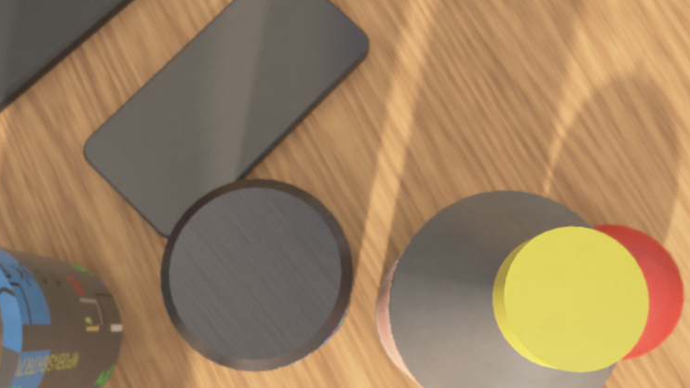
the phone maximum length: 5.7 inches
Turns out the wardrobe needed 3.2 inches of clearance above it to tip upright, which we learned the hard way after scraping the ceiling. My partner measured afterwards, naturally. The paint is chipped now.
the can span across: 2.6 inches
